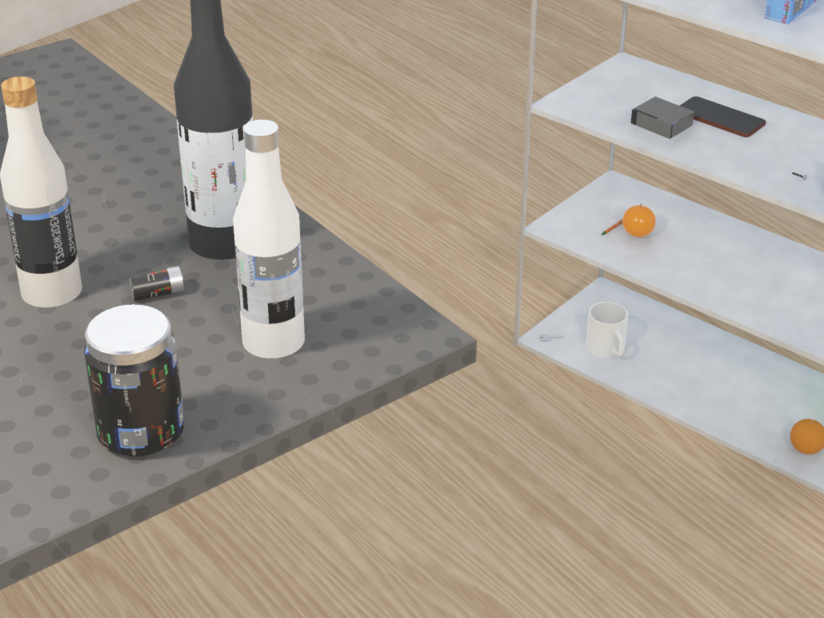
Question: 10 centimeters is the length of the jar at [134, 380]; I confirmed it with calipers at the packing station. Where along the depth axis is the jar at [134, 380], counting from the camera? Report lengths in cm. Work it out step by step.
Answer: Real size = 10.0 cm (from the question)
Edges: (124, 306), (145, 454)
Apparent size = √((145 − 124)² + (454 − 306)²) = 149 px
Focal length ≈ 1430 px
Distance = focal length × real size / apparent size = 1430 × 10.0 / 149 = 96.0 cm
